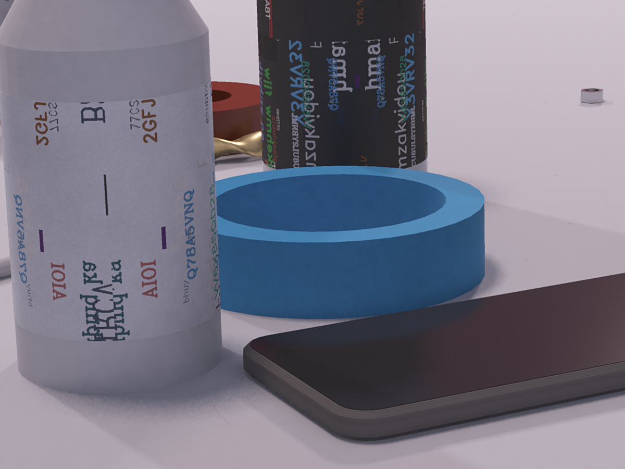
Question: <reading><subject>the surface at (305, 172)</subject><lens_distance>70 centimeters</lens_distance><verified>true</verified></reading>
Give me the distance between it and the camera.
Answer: The camera is 70 centimeters from the surface at (305, 172).

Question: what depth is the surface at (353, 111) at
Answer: The depth is 72.6 centimeters.

